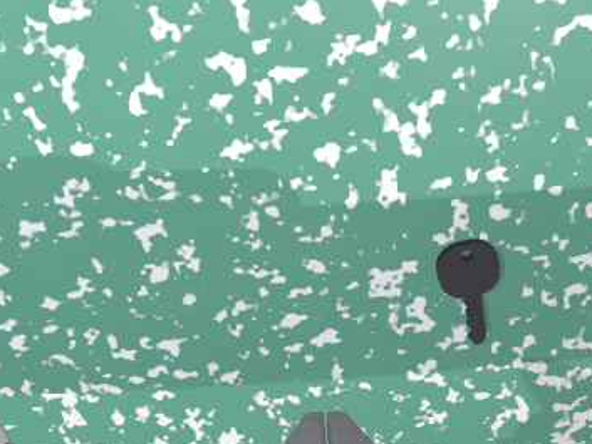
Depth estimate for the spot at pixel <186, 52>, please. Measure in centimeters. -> Somewhere near 21.3cm.
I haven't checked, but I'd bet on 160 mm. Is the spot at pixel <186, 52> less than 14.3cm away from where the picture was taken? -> No
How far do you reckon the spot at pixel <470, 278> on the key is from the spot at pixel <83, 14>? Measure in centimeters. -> ~14.1cm
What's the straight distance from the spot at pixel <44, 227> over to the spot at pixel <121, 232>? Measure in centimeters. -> I get 2.4cm.
